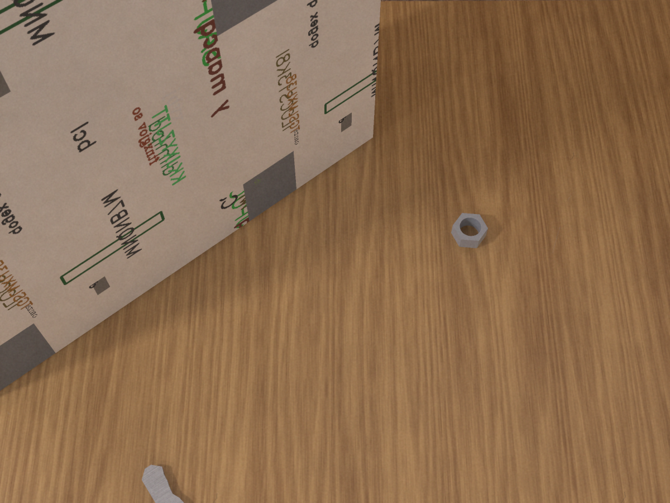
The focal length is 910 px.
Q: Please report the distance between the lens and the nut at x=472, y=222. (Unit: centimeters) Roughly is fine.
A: 39
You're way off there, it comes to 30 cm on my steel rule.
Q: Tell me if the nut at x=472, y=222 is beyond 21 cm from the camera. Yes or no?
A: yes
